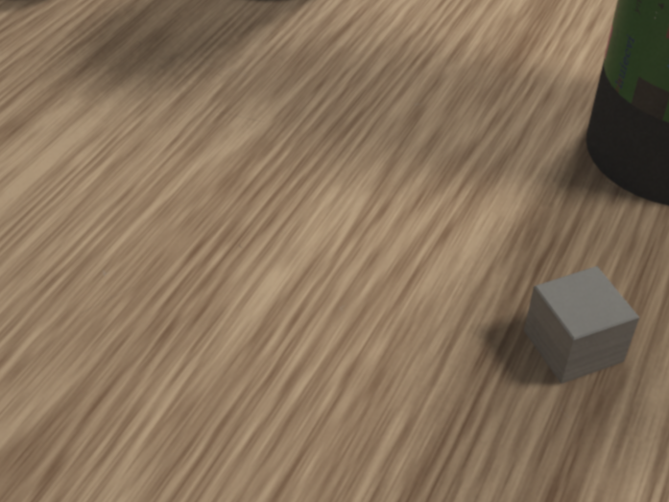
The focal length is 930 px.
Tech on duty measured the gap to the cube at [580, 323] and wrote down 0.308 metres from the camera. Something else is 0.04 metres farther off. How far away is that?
Going by the figure you gave, it's 0.348 metres.
